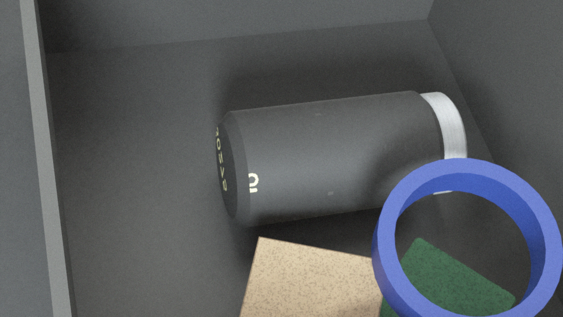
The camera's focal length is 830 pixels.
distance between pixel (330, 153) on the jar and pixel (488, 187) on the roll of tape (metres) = 0.09
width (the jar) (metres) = 0.068
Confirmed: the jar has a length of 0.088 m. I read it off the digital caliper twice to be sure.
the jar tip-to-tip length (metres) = 0.088
